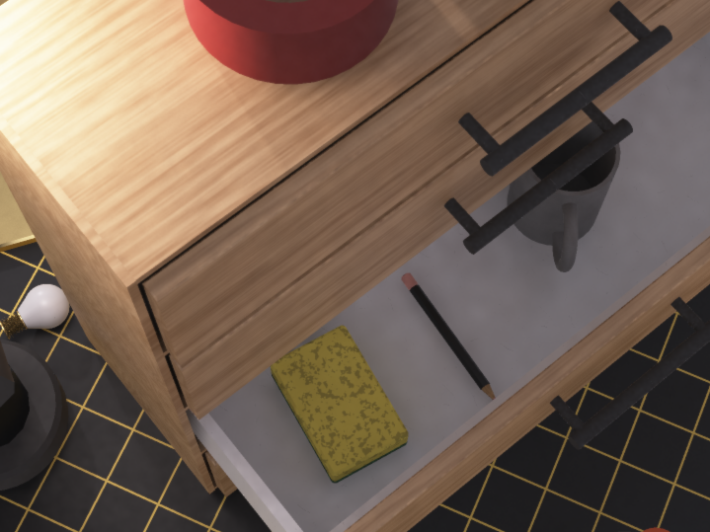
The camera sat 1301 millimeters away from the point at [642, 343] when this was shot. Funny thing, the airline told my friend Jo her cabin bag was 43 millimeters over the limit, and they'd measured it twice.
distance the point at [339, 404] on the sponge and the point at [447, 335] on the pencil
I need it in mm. 111 millimeters
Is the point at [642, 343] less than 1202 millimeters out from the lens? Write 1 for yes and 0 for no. 0
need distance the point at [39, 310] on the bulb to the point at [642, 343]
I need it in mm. 551 millimeters
